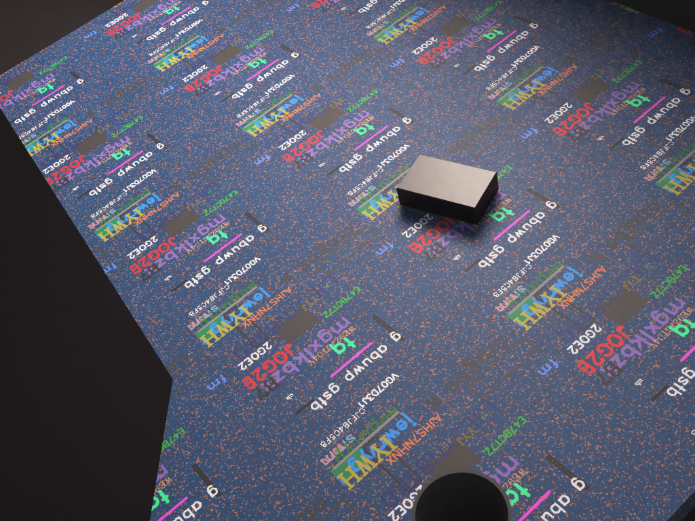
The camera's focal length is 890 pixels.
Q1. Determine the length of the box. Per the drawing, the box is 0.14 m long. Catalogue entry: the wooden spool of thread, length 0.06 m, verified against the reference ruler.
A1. 0.14 m.

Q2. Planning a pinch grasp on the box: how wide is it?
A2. 0.09 m.

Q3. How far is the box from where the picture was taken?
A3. 1.33 m.

